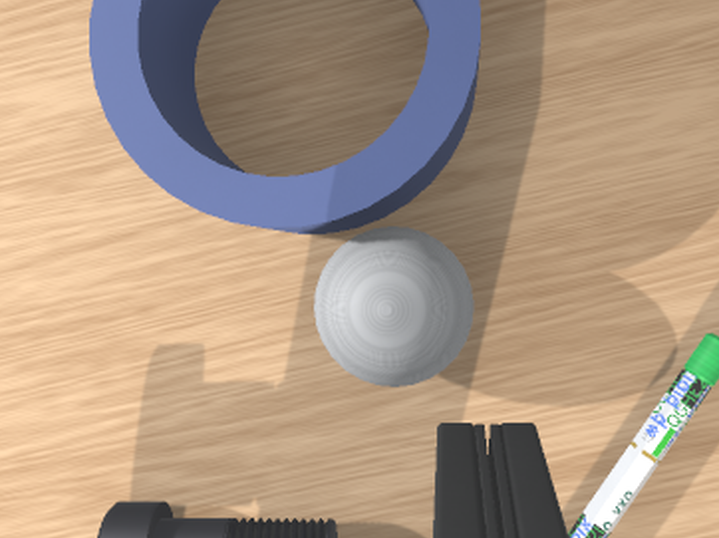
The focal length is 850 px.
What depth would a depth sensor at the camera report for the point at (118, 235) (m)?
0.272 metres
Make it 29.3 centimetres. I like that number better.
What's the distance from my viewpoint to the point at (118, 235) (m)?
0.272 metres
